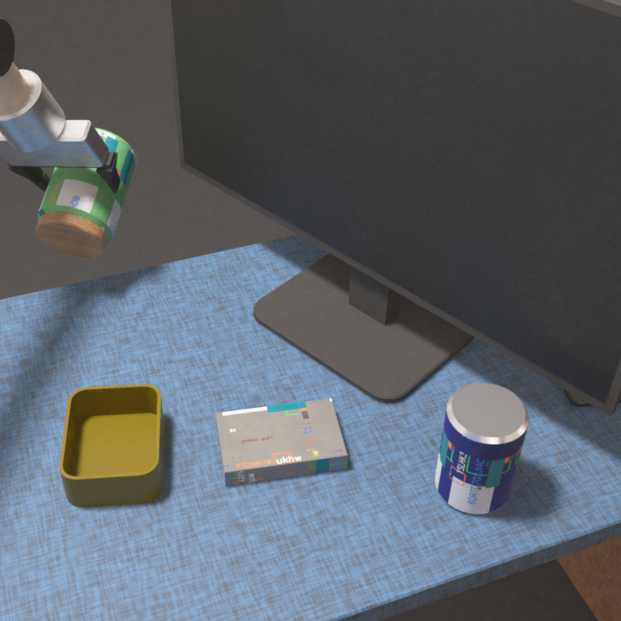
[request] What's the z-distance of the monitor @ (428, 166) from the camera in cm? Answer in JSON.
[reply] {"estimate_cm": 89.6}
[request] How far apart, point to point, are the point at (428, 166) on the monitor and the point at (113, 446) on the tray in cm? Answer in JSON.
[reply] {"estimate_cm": 41.6}
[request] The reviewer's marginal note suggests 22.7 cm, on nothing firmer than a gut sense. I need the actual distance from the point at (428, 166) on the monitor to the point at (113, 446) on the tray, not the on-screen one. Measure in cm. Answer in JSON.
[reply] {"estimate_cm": 41.6}
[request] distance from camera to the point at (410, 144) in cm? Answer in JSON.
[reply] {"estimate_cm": 89.9}
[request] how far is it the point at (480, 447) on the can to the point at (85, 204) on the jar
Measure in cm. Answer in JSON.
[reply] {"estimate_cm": 51.1}
